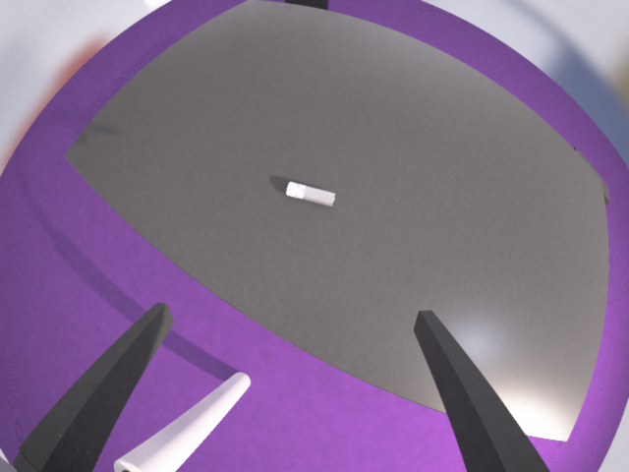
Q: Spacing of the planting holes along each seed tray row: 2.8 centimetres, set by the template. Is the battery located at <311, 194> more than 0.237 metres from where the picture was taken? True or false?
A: true
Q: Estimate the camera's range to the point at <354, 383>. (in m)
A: 1.017 metres
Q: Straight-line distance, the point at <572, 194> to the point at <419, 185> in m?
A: 0.539 metres
